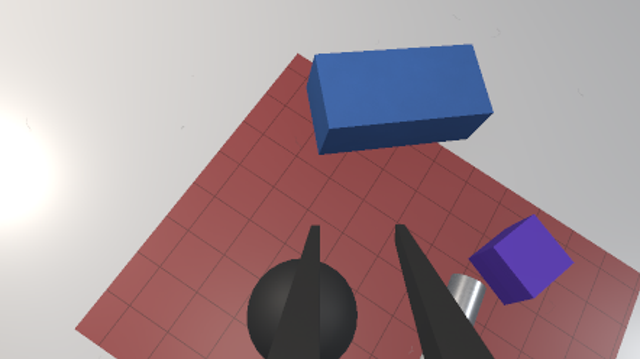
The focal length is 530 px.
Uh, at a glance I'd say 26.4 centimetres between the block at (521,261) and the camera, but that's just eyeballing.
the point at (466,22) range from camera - 38.8 centimetres.
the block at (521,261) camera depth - 29.3 centimetres.
